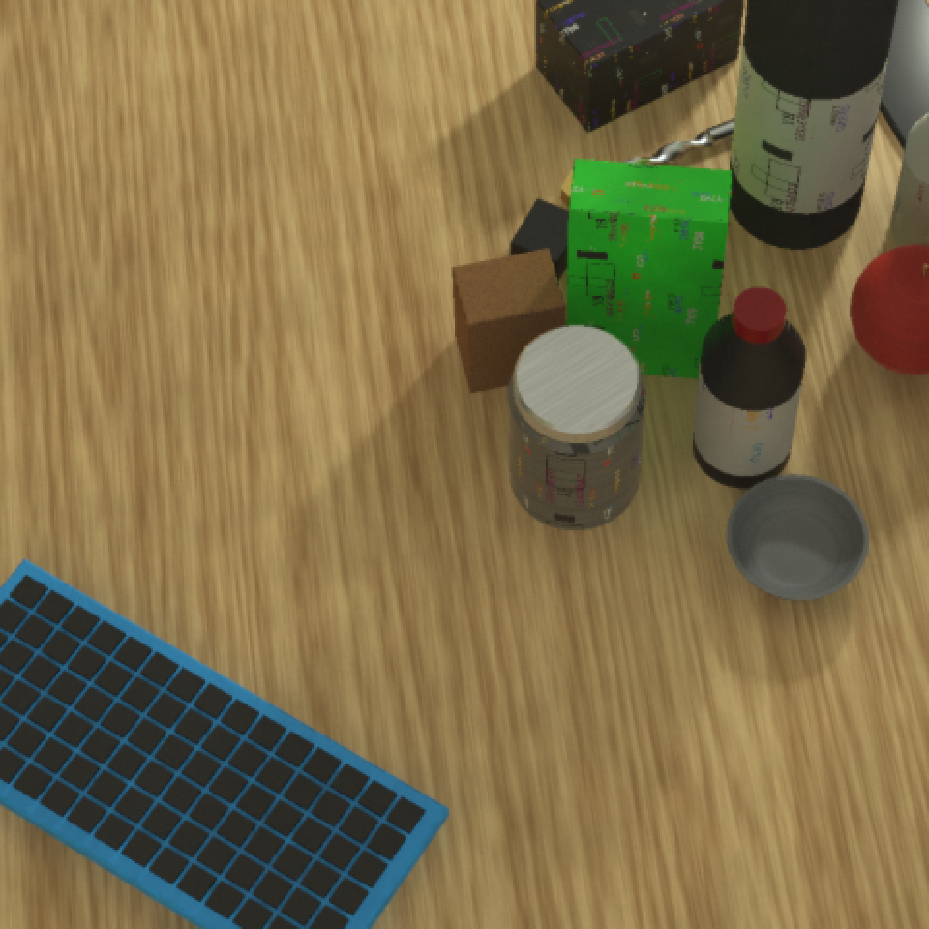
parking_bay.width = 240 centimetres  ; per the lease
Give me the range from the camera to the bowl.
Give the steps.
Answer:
Actual span ≈ 8.1 cm
Opposite edges: (749, 489), (845, 584)
Apparent span = √((845 - 749)² + (584 - 489)²) = 135 px
Focal length ≈ 2630 px
Distance from the camera = focal length · actual span / apparent span = 2630 · 8.1 / 135 = 157.8 cm
